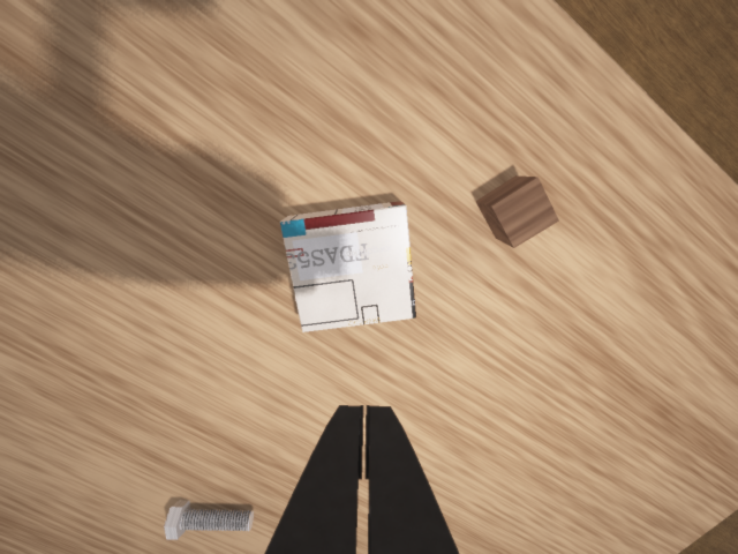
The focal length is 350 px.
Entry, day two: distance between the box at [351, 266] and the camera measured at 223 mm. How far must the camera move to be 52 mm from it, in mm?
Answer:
That comes to 171 mm.
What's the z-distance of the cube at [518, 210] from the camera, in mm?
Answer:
The distance between the lens and the cube at [518, 210] is 212 mm.
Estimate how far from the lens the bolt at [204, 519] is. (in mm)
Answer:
The z-distance from the camera to the bolt at [204, 519] is 303 mm.
